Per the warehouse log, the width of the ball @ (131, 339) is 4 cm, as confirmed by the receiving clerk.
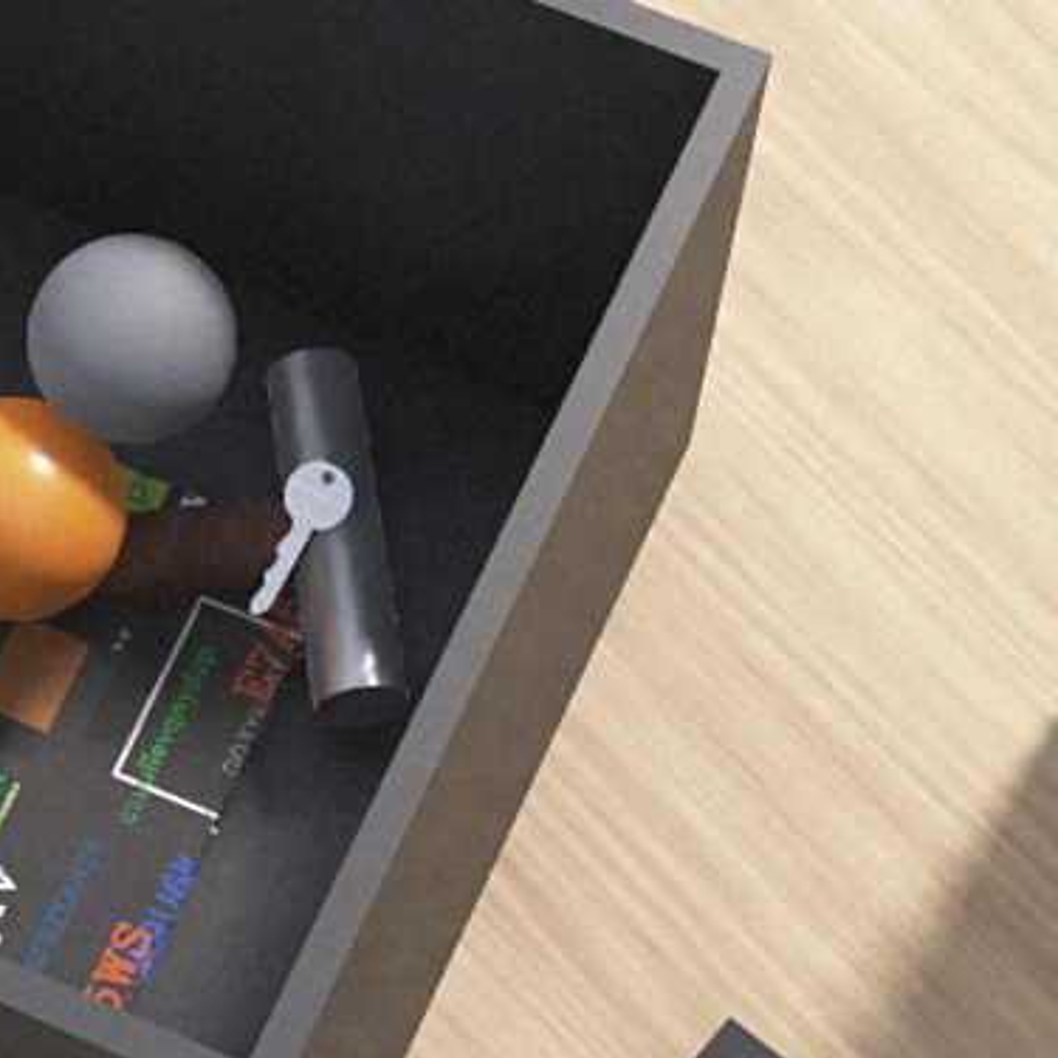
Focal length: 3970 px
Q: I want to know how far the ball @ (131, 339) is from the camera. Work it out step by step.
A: Physical span = 4.0 cm (given)
Edges: (29, 339), (235, 339)
Span in pixels = 235 - 29 = 206 px
Distance = focal length * physical span / span in pixels = 3970 * 4.0 / 206 = 77.1 cm
